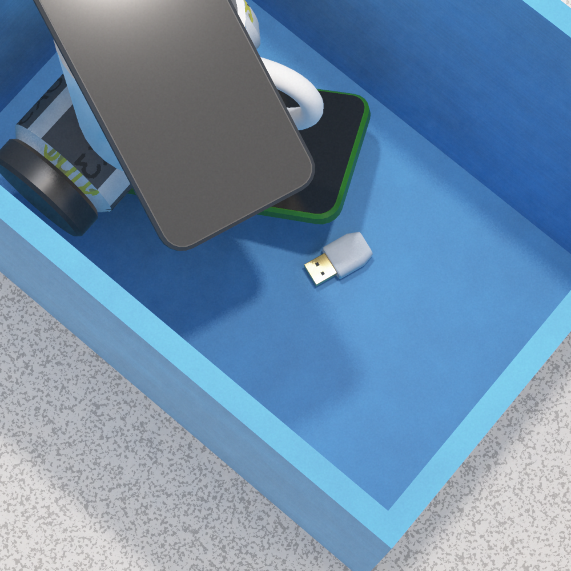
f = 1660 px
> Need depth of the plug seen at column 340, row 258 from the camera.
The plug seen at column 340, row 258 sits 0.818 metres from the camera.
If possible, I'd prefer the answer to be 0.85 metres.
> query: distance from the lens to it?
The z-distance from the camera to the plug seen at column 340, row 258 is 0.818 metres.
